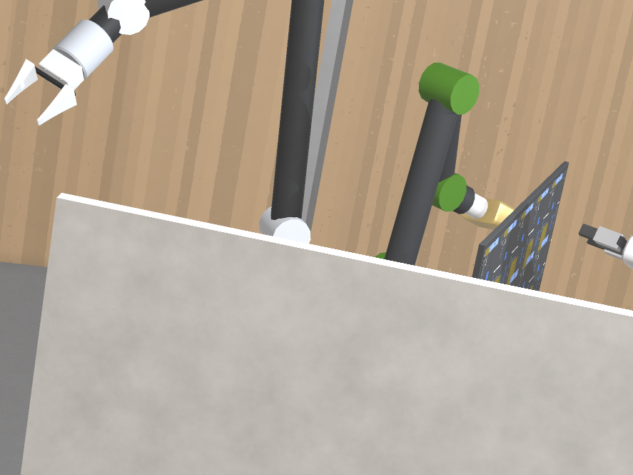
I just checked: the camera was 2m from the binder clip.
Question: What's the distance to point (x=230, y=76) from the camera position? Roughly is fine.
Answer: 5.4m

